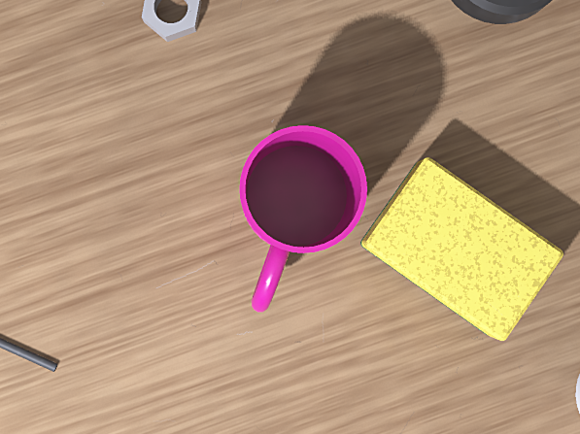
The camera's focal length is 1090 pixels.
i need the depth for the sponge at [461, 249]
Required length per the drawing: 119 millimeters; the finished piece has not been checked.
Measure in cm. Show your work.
Real size ~ 9.7 cm
Opposite edges: (391, 199), (532, 298)
Apparent size = sqrt((532 - 391)**2 + (298 - 199)**2) = 172 px
Depth = focal length * real size / apparent size = 1090 * 9.7 / 172 = 61.5 cm
